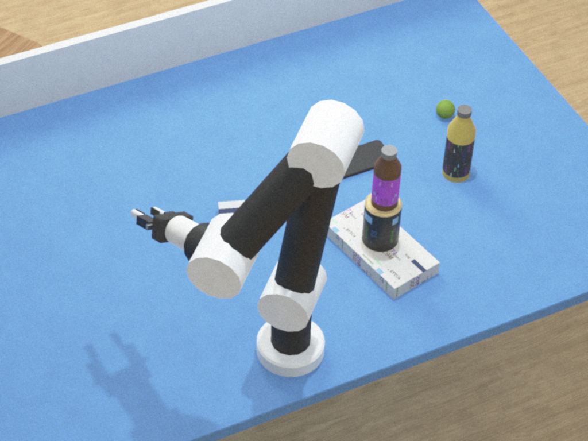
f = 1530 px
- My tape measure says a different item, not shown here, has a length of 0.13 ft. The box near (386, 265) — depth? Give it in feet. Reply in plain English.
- The range from the camera to the box near (386, 265) is 10 ft.
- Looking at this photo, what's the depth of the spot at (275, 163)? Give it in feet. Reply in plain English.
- The camera is separated from the spot at (275, 163) by 10.8 ft.
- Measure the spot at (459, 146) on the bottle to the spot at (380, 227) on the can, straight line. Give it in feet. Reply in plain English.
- Measured point to point, the spot at (459, 146) on the bottle and the spot at (380, 227) on the can are 1 ft apart.
